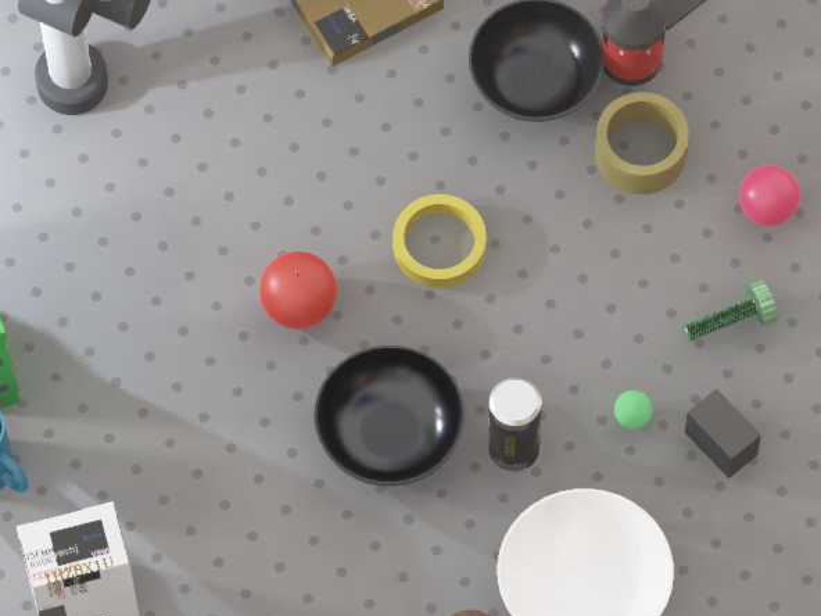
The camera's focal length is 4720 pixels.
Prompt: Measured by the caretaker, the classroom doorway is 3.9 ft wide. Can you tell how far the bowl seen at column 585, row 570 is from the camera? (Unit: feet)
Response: 15.9 ft.

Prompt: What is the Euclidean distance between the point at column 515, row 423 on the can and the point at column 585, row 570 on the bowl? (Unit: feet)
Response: 0.6 ft.

